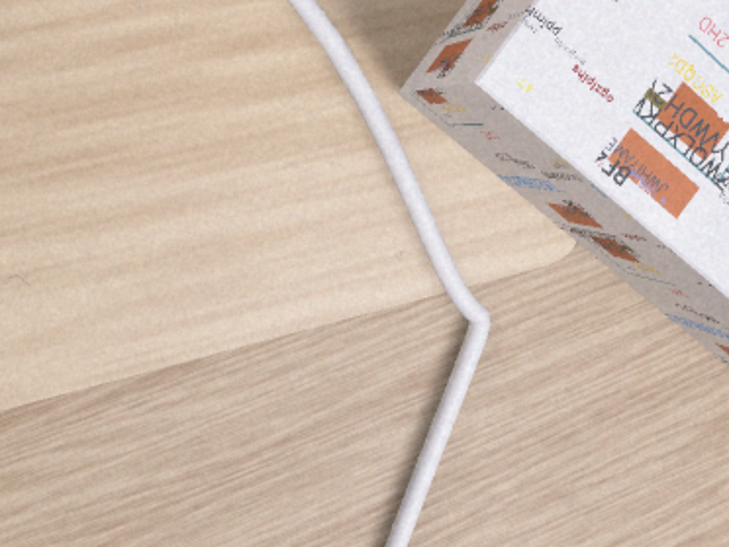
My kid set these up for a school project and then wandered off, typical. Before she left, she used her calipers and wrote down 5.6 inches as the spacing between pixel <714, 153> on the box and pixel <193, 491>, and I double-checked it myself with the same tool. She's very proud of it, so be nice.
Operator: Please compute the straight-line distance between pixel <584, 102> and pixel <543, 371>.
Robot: It comes to 3.6 inches.
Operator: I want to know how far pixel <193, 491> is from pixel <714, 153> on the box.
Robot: No need to estimate: it's 5.6 inches.
